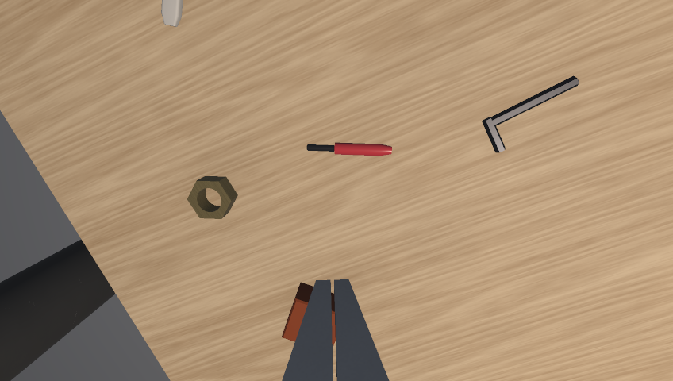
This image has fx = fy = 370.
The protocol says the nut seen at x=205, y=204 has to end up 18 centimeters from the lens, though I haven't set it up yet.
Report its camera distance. It's about 24.7 centimeters away.
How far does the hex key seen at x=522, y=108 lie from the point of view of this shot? 21.7 centimeters.
